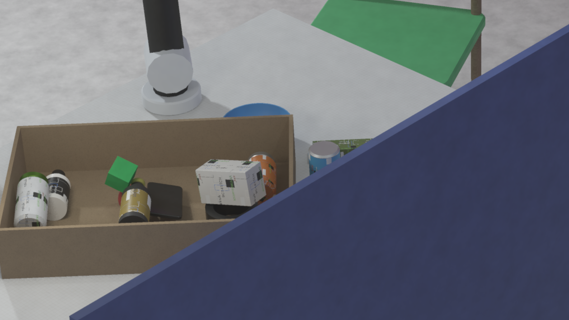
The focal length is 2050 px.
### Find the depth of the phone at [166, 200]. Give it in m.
4.31

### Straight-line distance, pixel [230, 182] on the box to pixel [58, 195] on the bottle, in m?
0.38

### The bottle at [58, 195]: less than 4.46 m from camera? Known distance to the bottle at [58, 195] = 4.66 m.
No

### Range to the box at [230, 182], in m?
4.54

